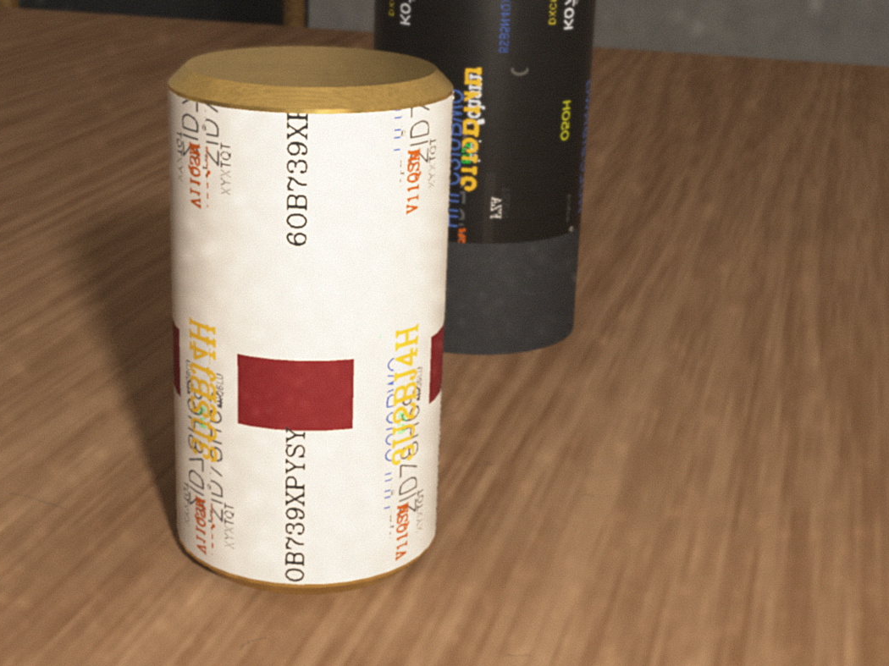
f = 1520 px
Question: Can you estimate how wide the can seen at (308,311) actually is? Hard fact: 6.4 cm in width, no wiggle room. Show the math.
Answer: Physical size = 6.4 cm (your figure)
No estimate is needed, so the answer is 6.4 cm.
